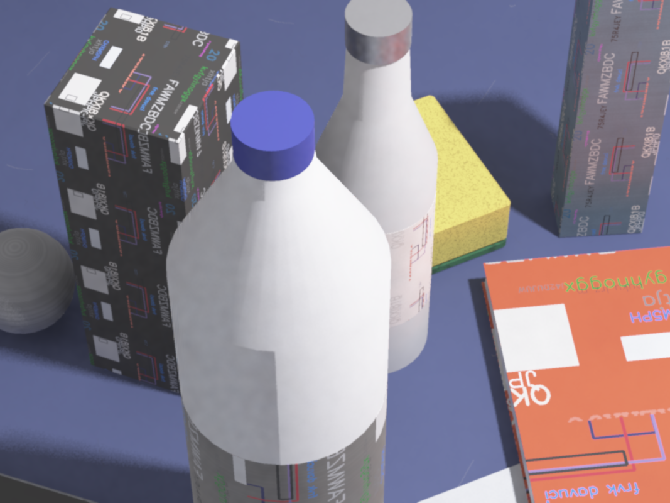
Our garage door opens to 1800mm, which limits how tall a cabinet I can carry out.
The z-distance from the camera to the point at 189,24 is 1131mm.
